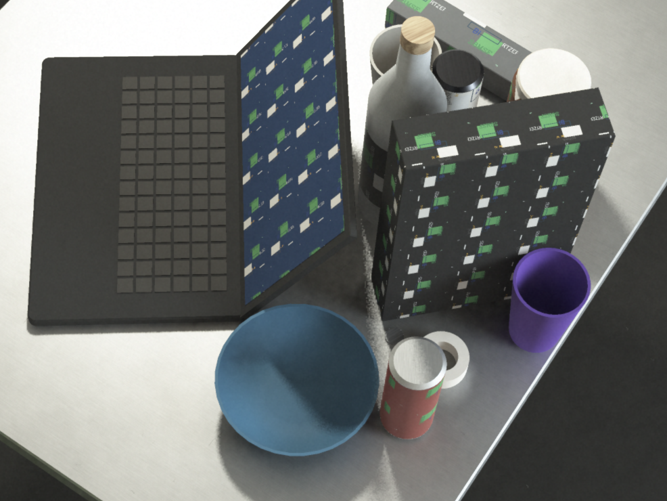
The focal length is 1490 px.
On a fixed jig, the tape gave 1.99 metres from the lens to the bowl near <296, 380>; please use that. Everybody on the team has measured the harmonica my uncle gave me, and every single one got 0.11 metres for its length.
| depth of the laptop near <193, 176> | 2.12 metres |
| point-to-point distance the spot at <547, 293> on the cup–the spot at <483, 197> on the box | 0.29 metres |
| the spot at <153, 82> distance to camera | 2.19 metres |
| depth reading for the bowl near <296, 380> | 1.99 metres |
